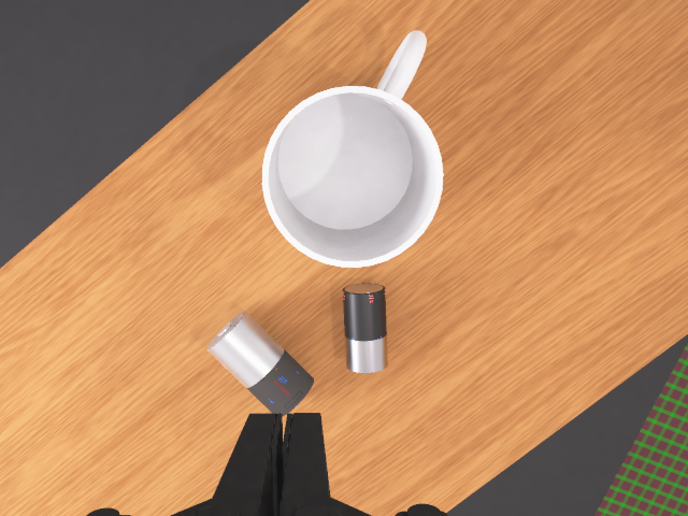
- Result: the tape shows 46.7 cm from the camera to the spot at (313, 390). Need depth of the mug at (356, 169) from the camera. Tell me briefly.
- 43.4 cm from the camera.
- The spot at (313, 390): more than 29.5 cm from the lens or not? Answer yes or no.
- Yes
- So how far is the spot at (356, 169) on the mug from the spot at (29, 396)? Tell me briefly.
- Straight line: 25.4 cm.
